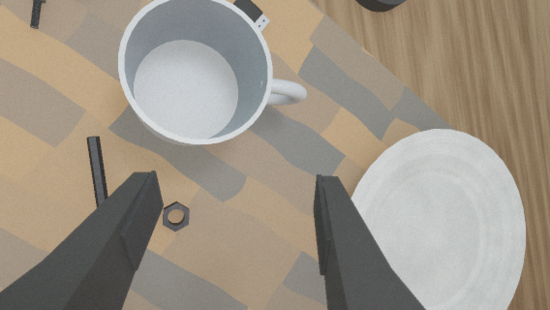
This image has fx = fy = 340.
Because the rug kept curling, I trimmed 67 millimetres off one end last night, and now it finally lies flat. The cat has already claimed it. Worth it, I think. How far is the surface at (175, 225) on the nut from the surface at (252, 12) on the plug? 181 millimetres
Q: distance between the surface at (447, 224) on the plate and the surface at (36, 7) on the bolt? 403 millimetres
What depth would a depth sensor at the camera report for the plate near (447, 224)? 358 millimetres
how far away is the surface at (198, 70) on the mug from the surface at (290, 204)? 137 millimetres
